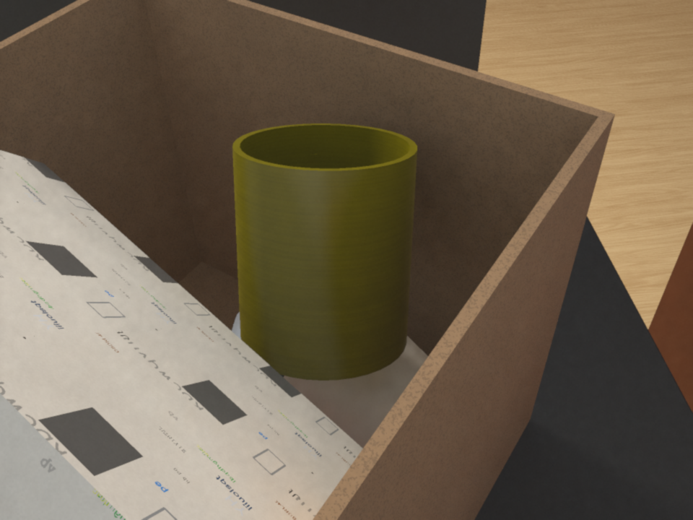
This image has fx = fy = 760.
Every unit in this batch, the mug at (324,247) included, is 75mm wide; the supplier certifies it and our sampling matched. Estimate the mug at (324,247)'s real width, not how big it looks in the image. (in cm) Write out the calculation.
Real size ≈ 7.5 cm (your figure)
Answer: 7.5 cm
